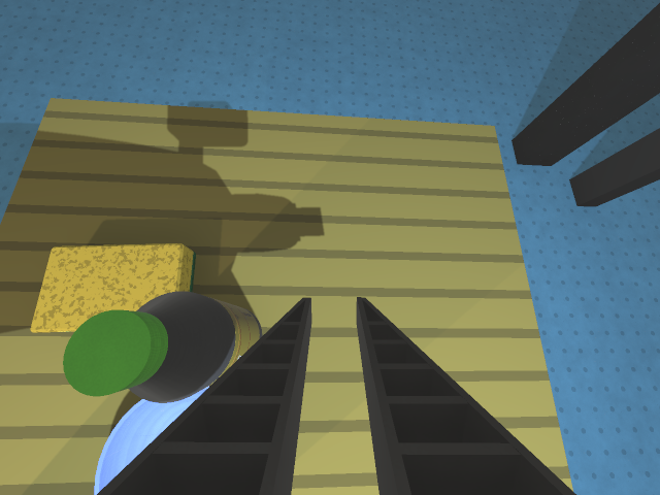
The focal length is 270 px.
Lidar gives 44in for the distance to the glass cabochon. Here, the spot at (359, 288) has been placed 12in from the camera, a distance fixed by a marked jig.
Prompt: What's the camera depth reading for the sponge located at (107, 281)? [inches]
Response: 10

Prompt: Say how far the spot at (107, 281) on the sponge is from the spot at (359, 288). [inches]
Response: 9.9

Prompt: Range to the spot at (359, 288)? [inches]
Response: 12

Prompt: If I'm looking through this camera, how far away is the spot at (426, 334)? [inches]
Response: 11.6

